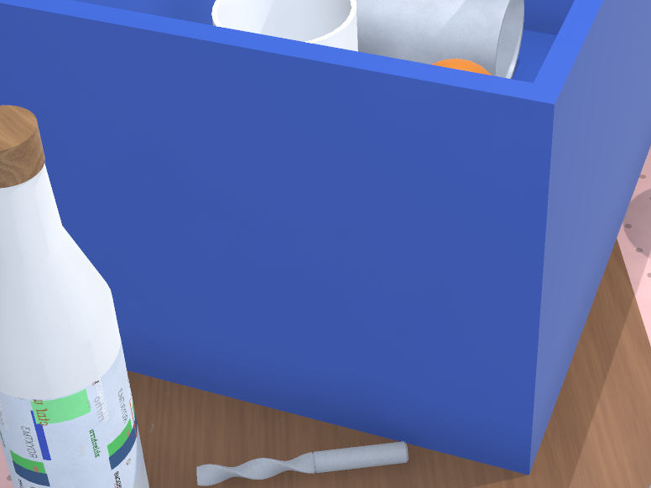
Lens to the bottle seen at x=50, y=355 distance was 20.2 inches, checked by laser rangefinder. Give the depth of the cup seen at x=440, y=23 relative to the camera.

31.7 inches

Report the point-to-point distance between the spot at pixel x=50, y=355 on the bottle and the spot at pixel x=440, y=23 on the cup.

14.7 inches

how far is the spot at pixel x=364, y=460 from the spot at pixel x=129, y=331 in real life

5 inches

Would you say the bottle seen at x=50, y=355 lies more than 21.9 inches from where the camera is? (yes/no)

No

